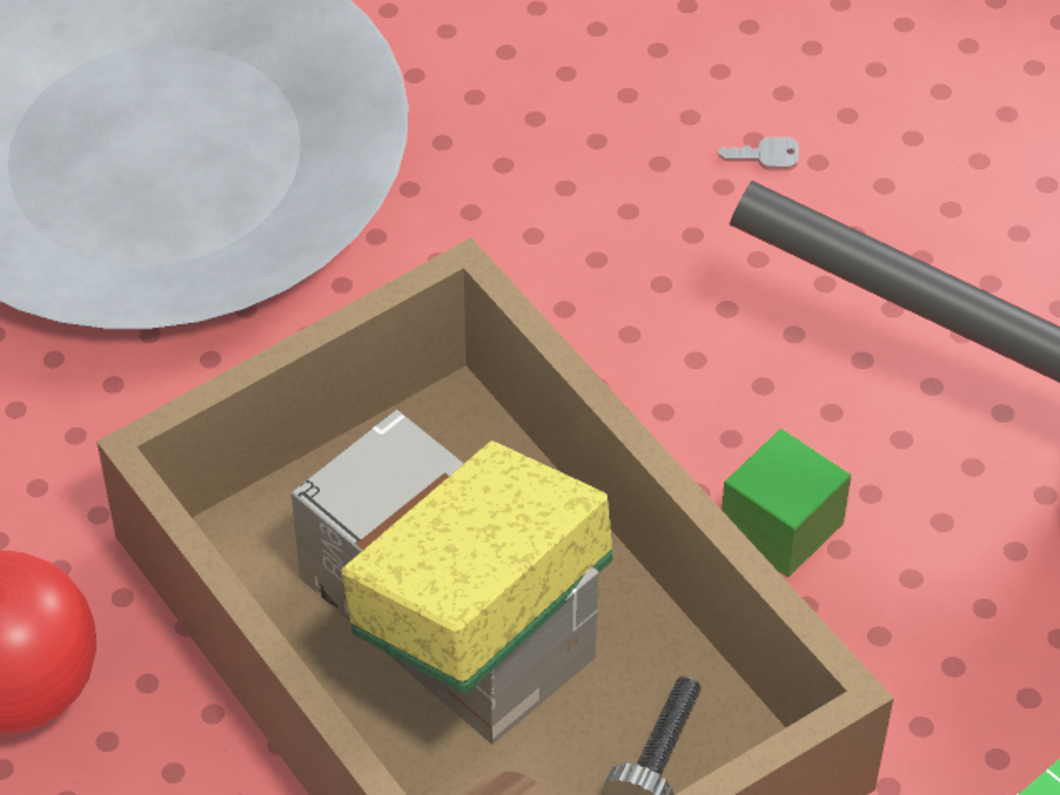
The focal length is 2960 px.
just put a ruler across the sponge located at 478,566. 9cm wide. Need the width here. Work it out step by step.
True span ~ 9.0 cm (given)
So the width is 9.0 cm.
